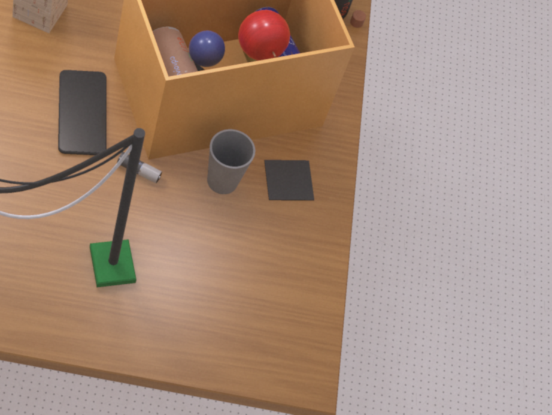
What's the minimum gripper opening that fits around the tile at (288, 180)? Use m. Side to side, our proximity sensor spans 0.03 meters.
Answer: Around 0.07 meters
